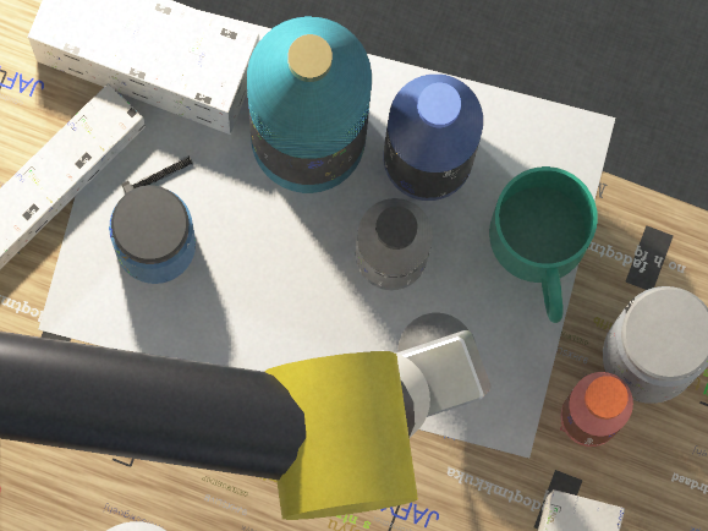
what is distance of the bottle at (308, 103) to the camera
approx. 2.47 metres
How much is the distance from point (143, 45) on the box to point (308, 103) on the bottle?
approx. 0.23 metres
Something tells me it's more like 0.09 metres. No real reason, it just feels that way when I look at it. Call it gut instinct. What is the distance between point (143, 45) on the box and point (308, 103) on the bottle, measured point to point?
approx. 0.23 metres
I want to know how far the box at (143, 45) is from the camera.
approx. 2.65 metres
